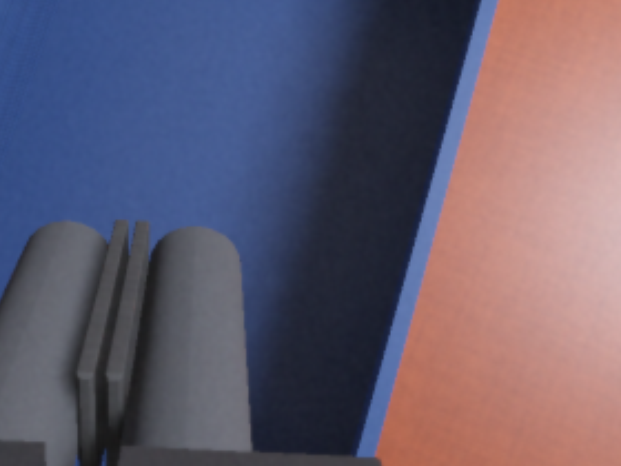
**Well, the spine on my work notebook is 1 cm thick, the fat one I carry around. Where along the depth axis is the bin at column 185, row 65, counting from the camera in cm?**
29.5 cm

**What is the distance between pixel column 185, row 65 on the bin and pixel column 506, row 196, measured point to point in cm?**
12.1 cm

